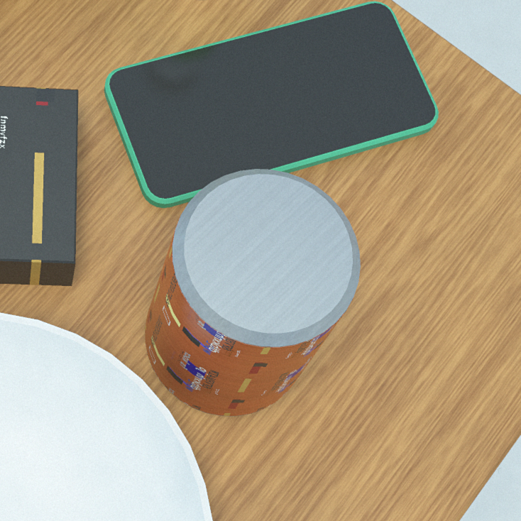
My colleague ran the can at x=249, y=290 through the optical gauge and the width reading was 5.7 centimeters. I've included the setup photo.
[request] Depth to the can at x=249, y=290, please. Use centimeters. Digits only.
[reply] 43.5
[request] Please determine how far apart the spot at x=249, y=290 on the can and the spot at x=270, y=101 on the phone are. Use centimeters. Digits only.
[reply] 13.6
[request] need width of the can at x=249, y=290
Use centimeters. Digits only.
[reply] 5.7
